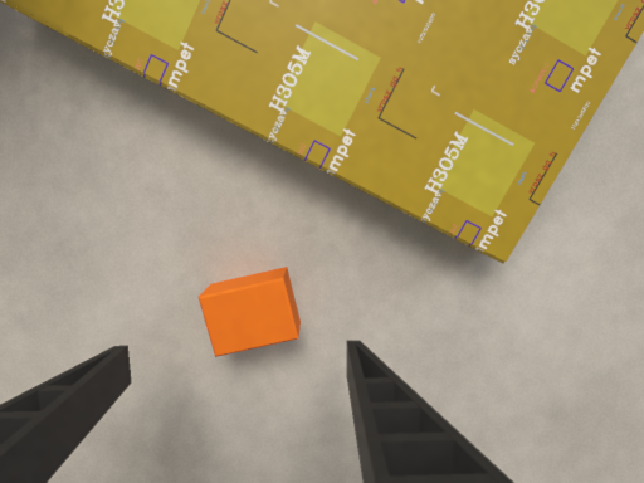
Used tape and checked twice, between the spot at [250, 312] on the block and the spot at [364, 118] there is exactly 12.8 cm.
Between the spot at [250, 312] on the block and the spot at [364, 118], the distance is 12.8 cm.
